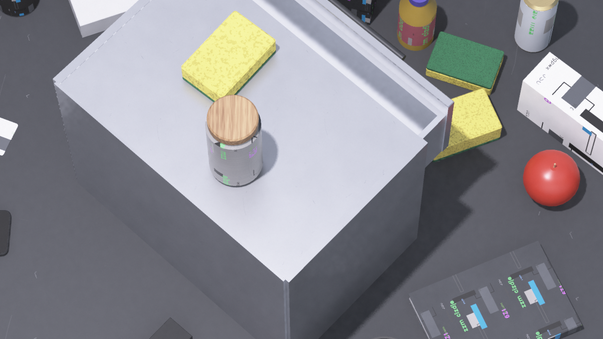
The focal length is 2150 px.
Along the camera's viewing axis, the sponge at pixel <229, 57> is 2.77 meters out.
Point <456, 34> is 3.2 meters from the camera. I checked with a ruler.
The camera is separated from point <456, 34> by 3.2 meters.
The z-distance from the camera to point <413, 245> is 3.06 meters.
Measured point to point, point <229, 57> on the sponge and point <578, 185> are 0.57 meters apart.
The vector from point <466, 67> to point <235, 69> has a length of 0.49 meters.
